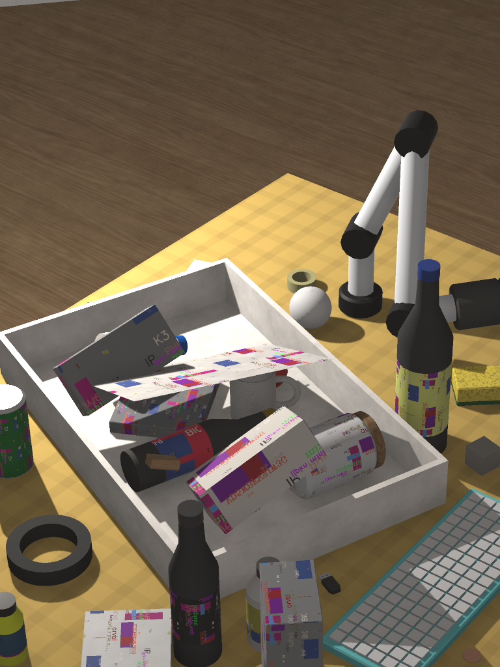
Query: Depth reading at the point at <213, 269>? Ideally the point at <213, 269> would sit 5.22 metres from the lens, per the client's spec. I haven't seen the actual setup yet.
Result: Around 2.6 metres.
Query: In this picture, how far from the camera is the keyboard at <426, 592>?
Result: Looks like 2.07 metres.
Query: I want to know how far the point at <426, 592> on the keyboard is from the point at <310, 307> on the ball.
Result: About 0.61 metres.
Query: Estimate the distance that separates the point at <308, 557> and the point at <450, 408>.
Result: Somewhere around 0.39 metres.
